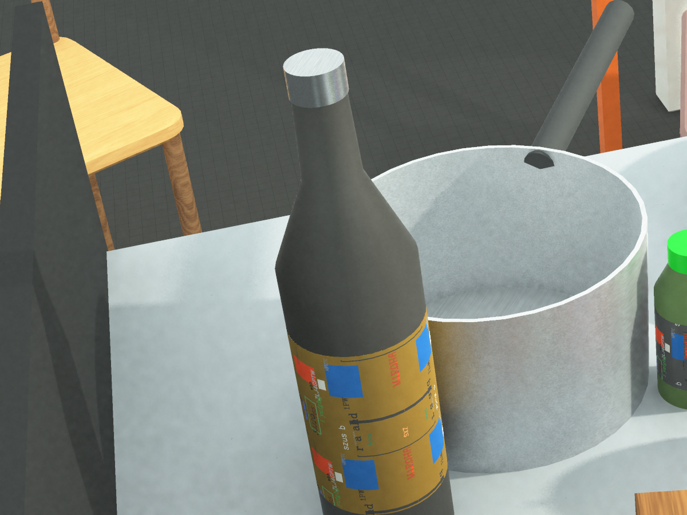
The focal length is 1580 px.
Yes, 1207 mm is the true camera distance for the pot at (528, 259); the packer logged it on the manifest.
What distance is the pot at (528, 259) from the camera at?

1207 mm

